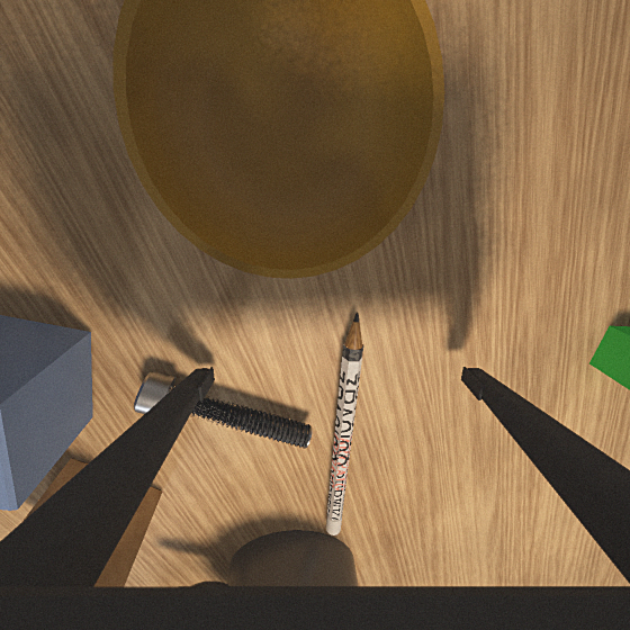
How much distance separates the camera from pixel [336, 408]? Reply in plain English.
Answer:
Maybe 6.3 in.
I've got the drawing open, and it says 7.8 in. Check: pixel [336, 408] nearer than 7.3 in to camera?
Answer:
No.
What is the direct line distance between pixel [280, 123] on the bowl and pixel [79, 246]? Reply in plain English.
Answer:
Straight line: 4.3 in.
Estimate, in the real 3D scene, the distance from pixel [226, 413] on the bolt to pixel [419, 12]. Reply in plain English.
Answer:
Straight line: 7.3 in.
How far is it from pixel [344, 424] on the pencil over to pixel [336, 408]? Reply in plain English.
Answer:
I get 0.5 in.
